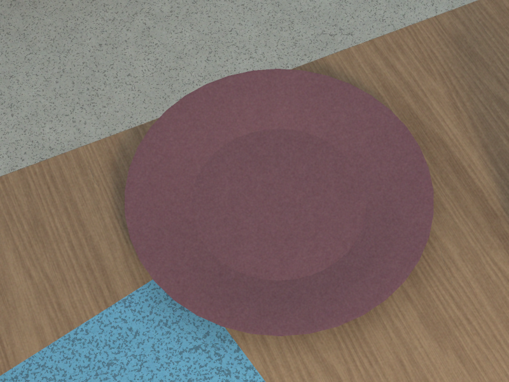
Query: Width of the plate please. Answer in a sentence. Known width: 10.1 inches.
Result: The stated value is 10.1 inches.
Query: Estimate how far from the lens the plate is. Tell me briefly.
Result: 31.1 inches.
